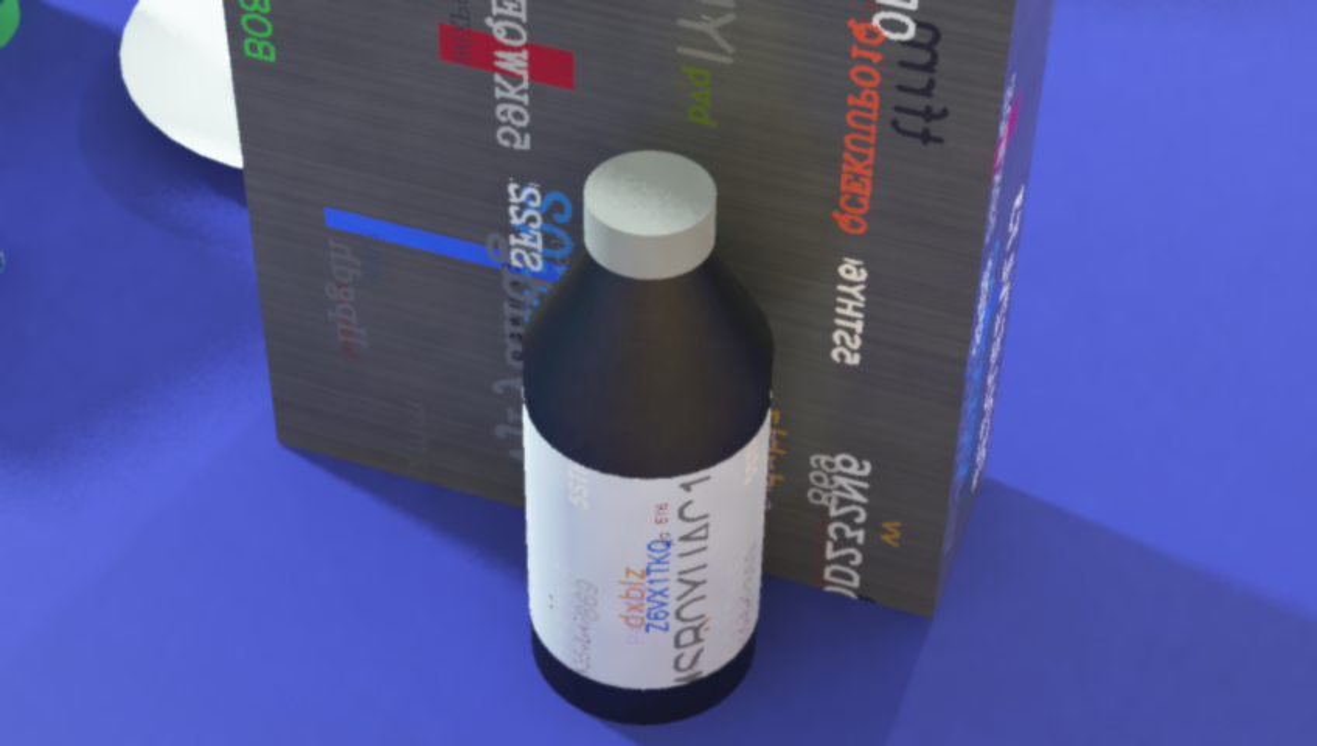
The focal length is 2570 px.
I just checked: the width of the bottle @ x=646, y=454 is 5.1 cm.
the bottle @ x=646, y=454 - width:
5.1 cm.
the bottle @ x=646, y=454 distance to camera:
52.2 cm.
